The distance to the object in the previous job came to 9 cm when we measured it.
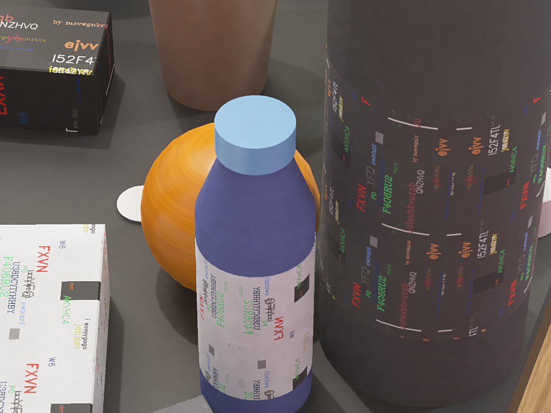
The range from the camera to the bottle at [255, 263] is 73.4 cm.
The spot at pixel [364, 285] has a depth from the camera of 76.9 cm.
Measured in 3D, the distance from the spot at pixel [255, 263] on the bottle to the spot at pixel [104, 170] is 19.4 cm.
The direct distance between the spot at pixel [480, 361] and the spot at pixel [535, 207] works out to 7.4 cm.
